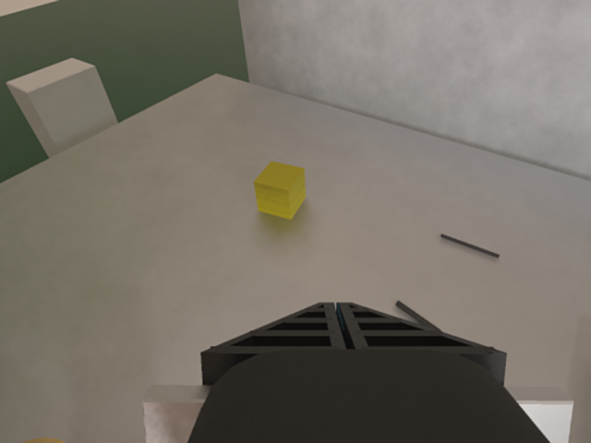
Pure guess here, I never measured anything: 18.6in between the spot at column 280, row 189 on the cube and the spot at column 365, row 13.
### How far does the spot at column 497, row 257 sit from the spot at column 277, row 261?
9in or so.

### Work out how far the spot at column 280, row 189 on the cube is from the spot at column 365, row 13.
Looks like 15.2in.

